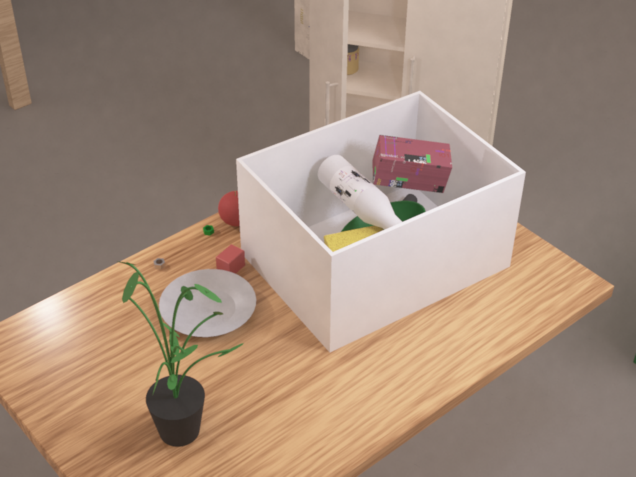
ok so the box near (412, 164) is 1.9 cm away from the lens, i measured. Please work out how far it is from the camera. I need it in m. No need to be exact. I think there's been a mix-up: it looks like 1.9 m, not 1.9 cm.
